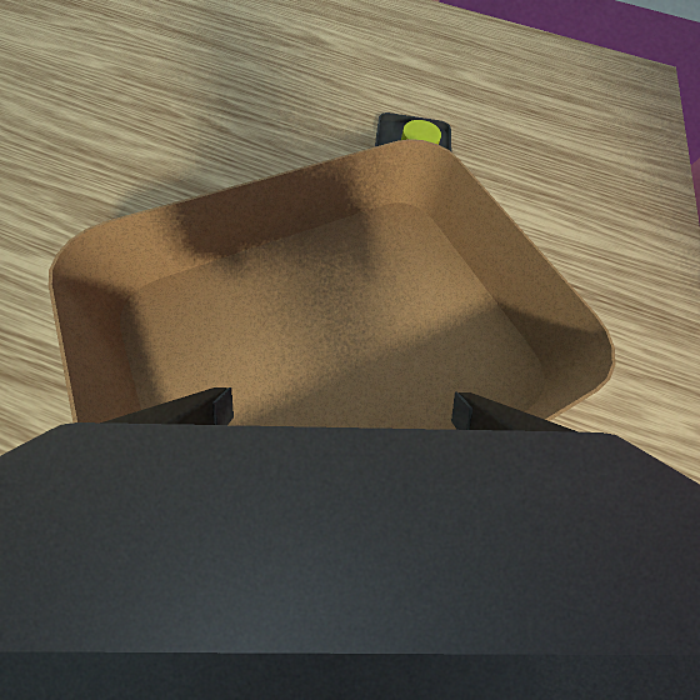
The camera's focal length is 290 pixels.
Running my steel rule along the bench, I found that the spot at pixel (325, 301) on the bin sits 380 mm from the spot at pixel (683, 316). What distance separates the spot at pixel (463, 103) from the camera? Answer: approx. 431 mm
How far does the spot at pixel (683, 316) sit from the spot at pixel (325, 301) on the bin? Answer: 380 mm
